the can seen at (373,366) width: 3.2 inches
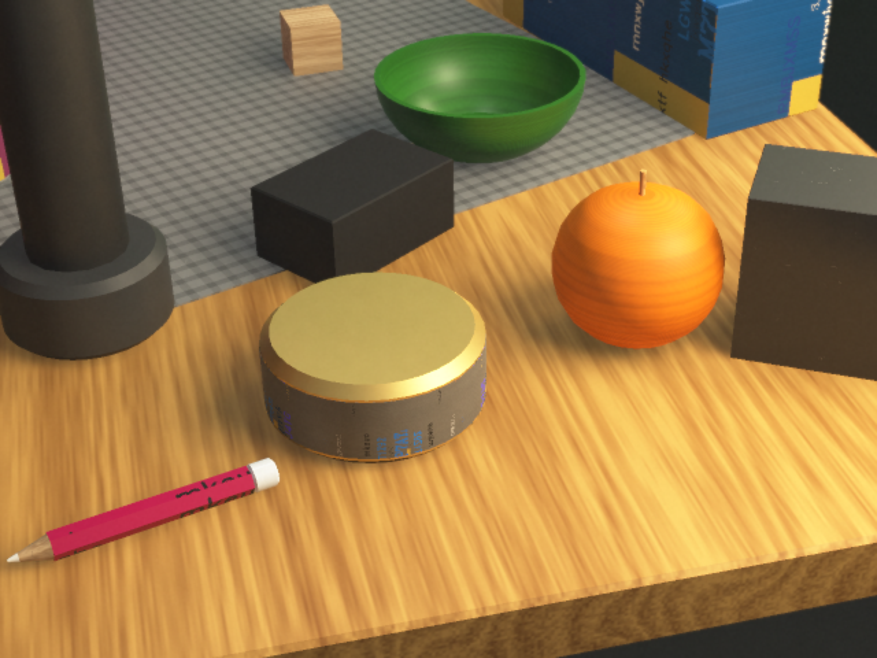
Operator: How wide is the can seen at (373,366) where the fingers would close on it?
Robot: 3.2 inches
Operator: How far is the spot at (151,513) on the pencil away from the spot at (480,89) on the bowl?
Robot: 13.9 inches
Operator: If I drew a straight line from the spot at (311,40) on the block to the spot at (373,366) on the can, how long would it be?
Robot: 13.5 inches
